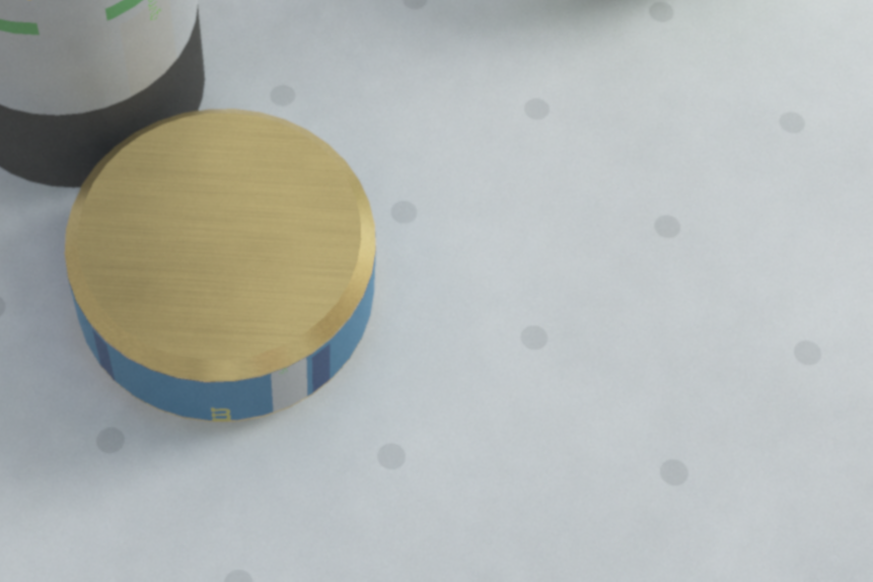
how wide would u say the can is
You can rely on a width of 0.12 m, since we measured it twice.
0.12 m
